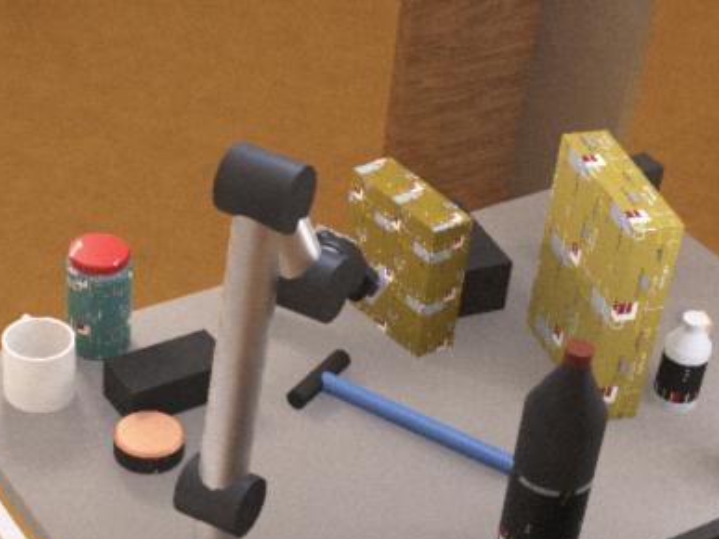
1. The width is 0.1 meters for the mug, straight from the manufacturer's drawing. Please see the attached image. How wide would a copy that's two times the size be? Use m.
0.2
